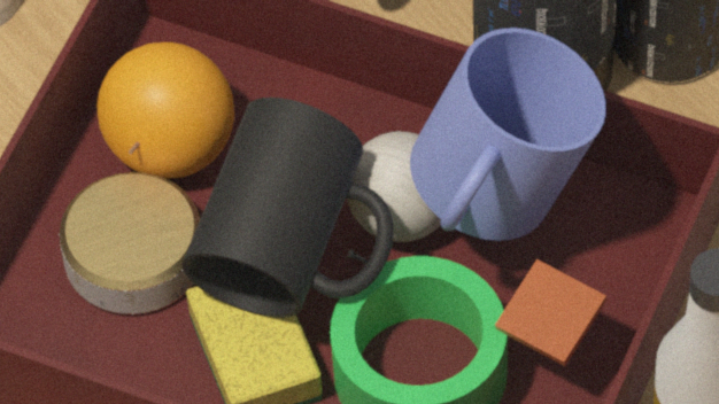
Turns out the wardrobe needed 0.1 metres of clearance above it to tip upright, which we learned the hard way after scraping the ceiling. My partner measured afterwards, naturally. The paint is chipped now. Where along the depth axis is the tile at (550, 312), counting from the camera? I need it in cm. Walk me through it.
Actual size ≈ 4.8 cm
Opposite edges: (517, 291), (585, 333)
Size in pixels = sqrt((585 - 517)^2 + (333 - 291)^2) = 80 px
Focal length ≈ 3580 px
Depth = focal length * actual size / size in pixels = 3580 * 4.8 / 80 = 214.8 cm
